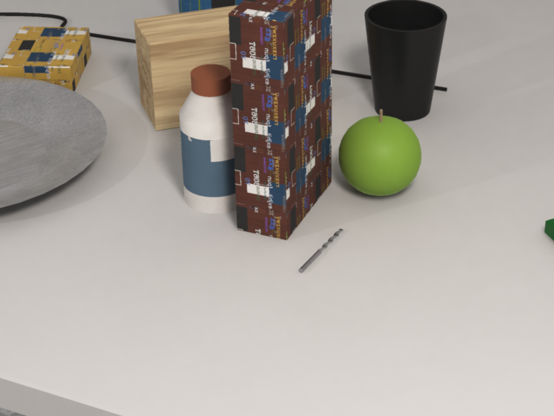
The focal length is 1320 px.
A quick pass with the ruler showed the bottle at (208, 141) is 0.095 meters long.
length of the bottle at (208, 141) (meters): 0.095
